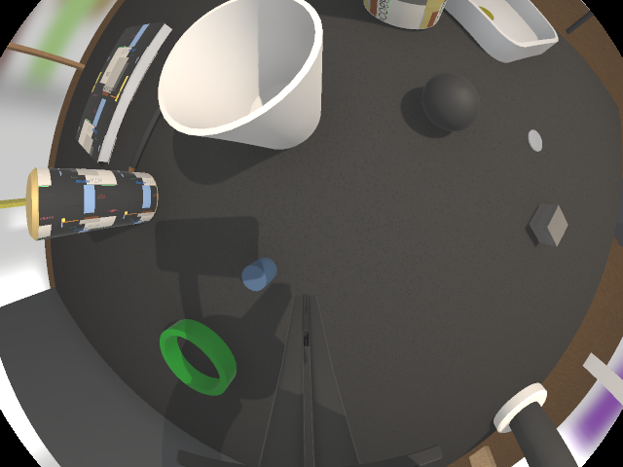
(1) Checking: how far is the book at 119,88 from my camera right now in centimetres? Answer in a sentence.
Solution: The book at 119,88 has a depth from the camera of 16.3 centimeters.
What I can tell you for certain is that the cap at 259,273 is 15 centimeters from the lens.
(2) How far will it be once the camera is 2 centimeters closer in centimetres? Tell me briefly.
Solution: Going by the figure you gave, it's 13 centimeters.
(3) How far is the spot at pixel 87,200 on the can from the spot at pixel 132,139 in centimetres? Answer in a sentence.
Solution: Measured point to point, the spot at pixel 87,200 on the can and the spot at pixel 132,139 are 12.8 centimeters apart.
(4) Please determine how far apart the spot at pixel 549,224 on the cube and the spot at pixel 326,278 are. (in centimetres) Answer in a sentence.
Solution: Between the spot at pixel 549,224 on the cube and the spot at pixel 326,278, the distance is 19.3 centimeters.
